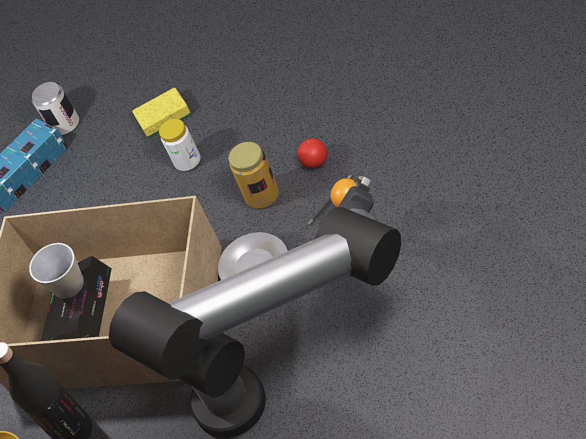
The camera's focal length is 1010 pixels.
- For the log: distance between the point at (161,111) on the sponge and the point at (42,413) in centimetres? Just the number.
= 80
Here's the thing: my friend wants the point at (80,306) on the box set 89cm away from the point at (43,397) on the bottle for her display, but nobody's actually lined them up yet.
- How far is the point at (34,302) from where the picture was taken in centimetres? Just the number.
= 208
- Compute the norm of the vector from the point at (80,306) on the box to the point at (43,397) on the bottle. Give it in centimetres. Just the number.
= 25
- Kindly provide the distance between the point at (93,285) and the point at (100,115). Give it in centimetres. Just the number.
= 55
